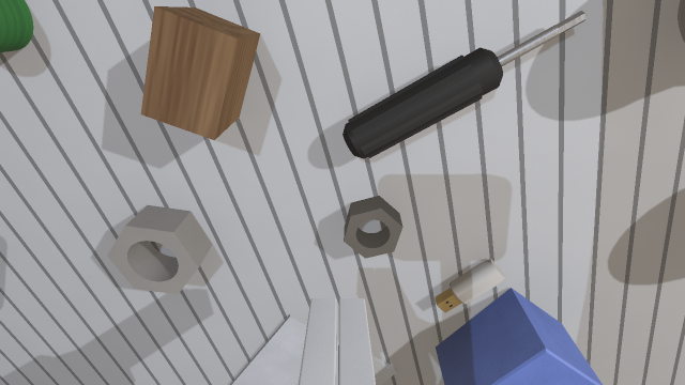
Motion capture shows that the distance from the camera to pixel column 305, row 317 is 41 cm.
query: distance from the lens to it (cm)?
41 centimeters.

